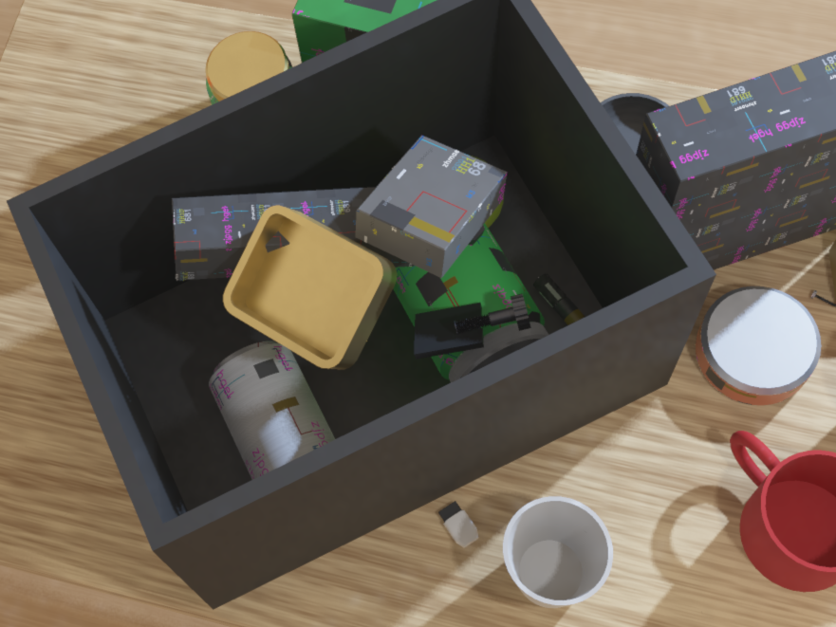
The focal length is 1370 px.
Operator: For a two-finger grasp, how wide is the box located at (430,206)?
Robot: I'd say 2.8 in.
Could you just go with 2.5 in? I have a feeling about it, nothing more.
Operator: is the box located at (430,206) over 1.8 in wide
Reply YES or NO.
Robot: YES
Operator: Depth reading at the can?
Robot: About 39.5 in.
